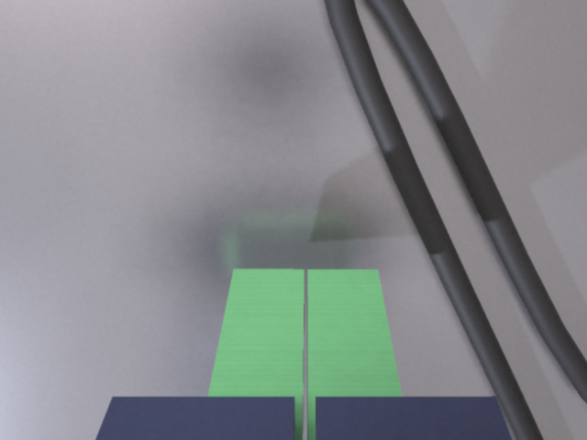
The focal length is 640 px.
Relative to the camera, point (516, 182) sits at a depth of 129 mm.
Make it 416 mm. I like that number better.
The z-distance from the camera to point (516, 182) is 129 mm.
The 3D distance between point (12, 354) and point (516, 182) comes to 110 mm.
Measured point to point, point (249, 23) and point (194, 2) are 11 mm apart.
